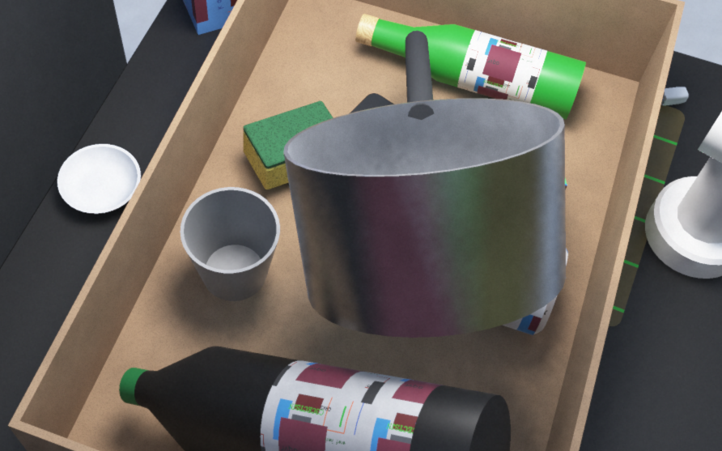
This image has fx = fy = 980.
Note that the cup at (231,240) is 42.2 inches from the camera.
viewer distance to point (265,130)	43.1 inches
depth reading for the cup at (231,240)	42.2 inches
